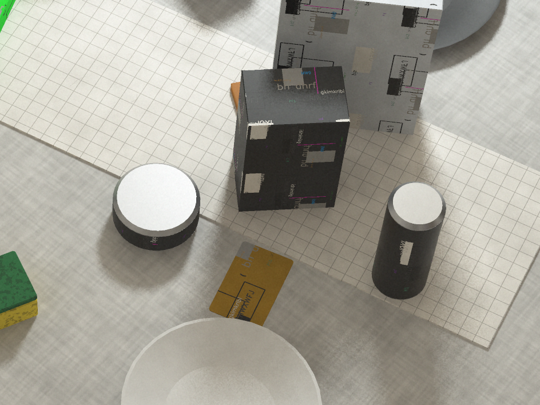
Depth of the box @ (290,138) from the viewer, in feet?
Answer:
About 6 ft.
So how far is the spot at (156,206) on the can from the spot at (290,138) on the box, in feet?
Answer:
About 0.5 ft.
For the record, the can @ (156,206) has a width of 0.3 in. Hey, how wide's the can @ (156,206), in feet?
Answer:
It looks closer to 0.3 ft, so I'd double-check that 0.3 in.
